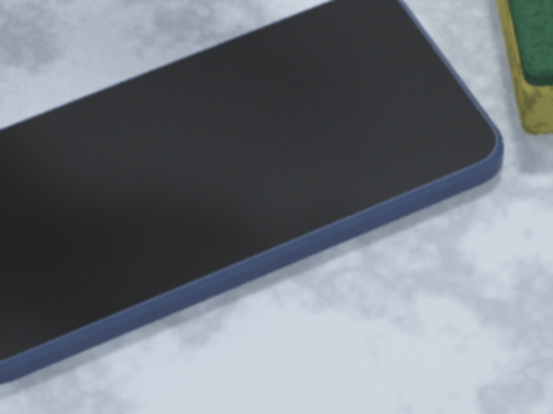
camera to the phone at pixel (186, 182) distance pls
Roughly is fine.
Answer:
55 cm.
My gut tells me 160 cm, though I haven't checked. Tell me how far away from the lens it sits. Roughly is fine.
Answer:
55 cm.
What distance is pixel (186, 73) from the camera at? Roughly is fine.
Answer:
57 cm.
